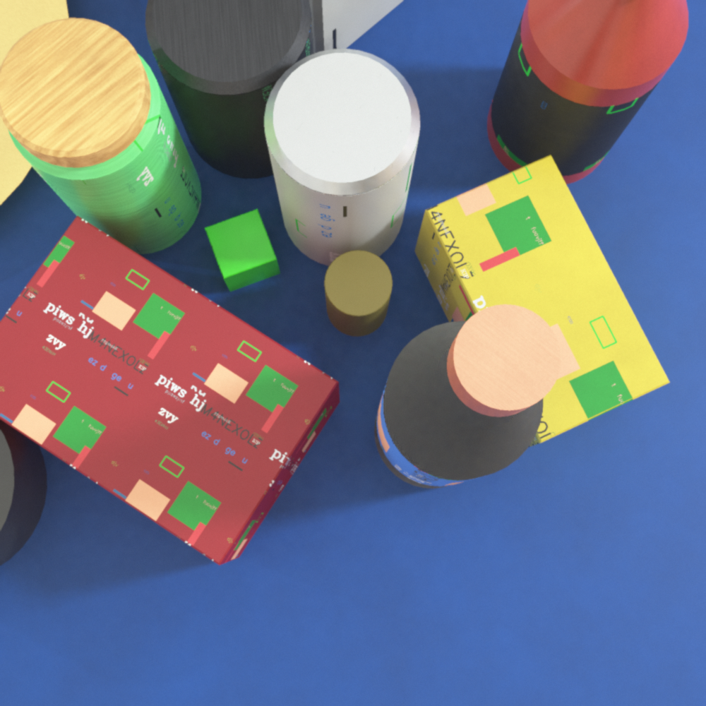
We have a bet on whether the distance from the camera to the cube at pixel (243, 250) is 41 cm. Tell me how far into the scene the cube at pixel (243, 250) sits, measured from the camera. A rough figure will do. 47 cm
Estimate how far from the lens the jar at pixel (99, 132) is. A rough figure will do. 36 cm
